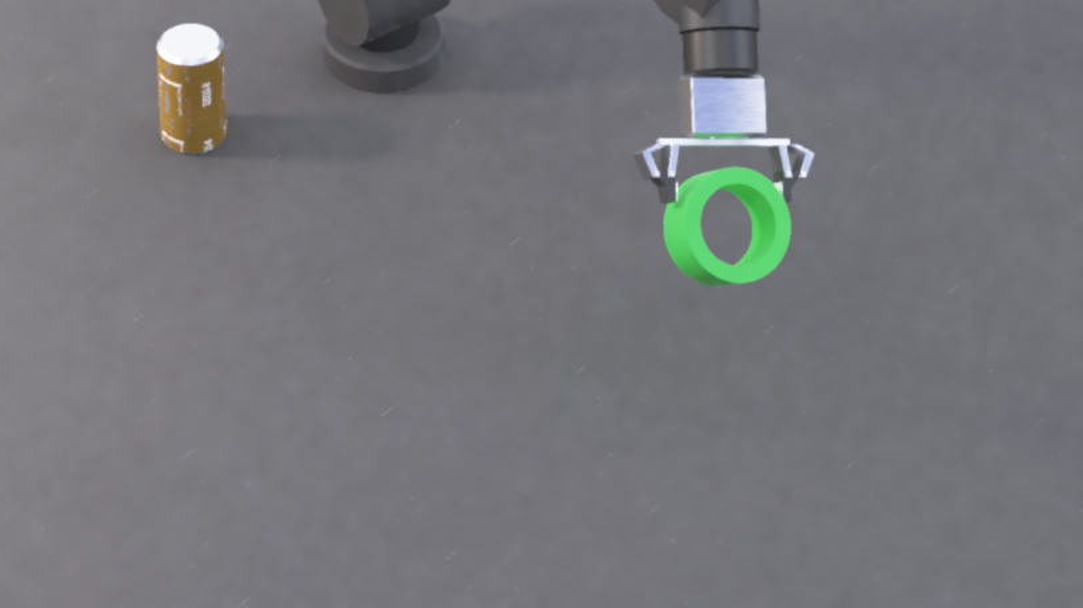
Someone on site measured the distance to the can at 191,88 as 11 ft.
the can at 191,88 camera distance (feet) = 11
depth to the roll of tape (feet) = 10.2
